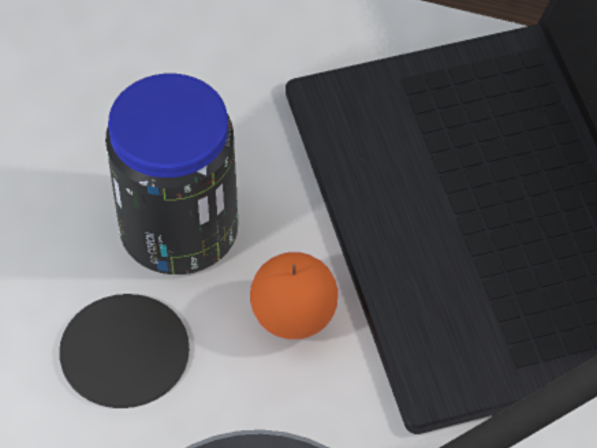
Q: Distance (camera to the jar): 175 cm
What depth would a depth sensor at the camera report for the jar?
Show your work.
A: Distance ≈ 175.0 cm (as stated)
No estimate is needed, so the answer is 175.0 cm.
